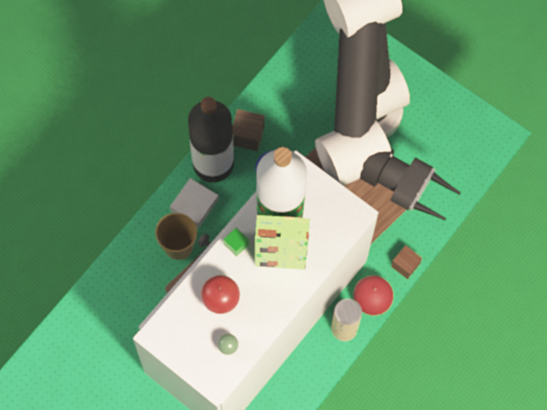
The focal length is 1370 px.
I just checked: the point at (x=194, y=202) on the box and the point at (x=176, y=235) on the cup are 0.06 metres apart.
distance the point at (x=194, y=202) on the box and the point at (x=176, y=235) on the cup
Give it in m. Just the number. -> 0.06
